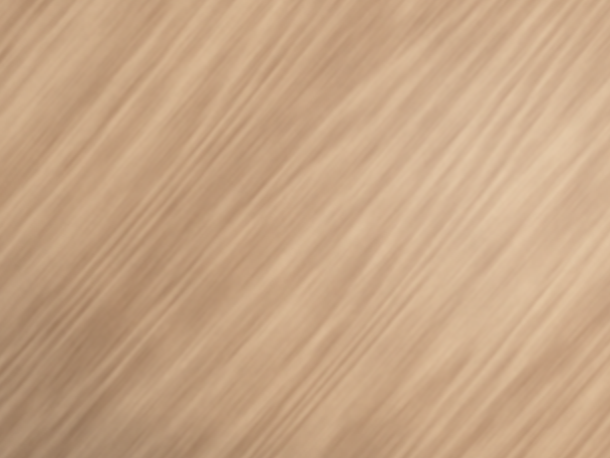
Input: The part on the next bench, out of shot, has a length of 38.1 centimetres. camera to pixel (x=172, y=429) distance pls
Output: 23.4 centimetres
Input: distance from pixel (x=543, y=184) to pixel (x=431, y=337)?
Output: 5.1 centimetres
